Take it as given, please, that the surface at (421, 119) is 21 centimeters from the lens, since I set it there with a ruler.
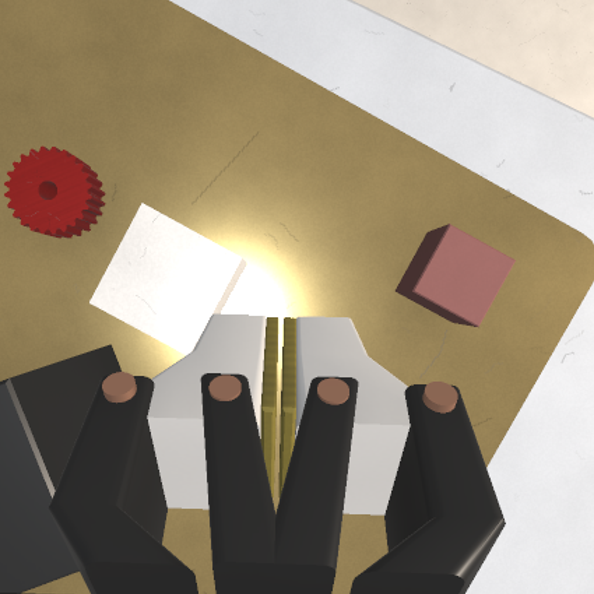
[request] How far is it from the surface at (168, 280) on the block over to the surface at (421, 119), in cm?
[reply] 12
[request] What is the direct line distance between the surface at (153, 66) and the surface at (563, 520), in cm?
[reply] 24.7
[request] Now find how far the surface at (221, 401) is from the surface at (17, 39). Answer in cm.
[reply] 19.4
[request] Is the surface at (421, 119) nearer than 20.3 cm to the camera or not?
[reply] No.
